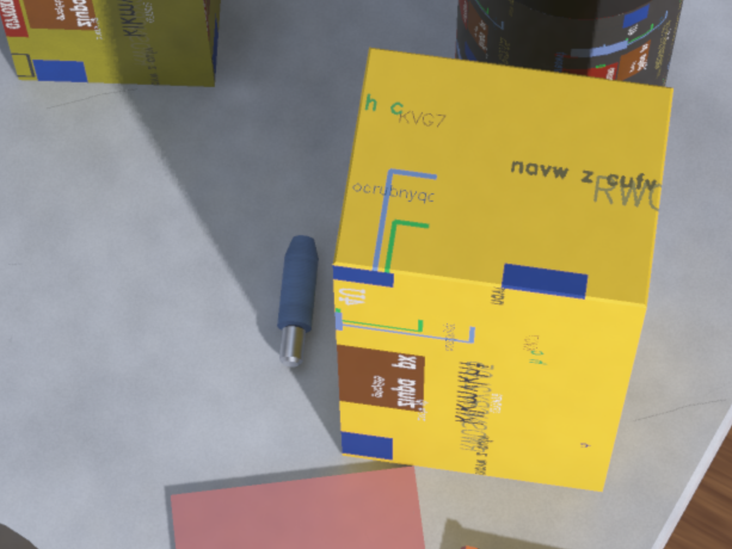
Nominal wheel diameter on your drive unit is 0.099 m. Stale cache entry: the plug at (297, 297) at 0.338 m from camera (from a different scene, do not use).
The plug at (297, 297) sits 0.999 m from the camera.
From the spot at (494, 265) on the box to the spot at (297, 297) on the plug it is 0.19 m.
